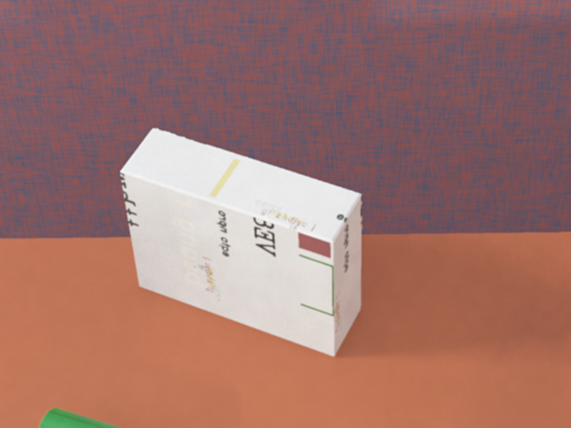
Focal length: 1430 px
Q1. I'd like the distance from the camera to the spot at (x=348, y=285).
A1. 53.7 centimetres

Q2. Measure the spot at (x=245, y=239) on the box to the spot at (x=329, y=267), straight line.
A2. 3.4 centimetres

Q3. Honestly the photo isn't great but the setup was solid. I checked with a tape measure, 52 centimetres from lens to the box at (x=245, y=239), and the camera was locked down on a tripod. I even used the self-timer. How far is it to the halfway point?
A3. 26 centimetres

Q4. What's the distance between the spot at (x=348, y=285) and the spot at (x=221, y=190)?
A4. 6.2 centimetres

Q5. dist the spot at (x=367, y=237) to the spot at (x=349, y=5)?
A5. 27.2 centimetres

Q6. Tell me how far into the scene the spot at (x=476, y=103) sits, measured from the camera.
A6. 88.4 centimetres

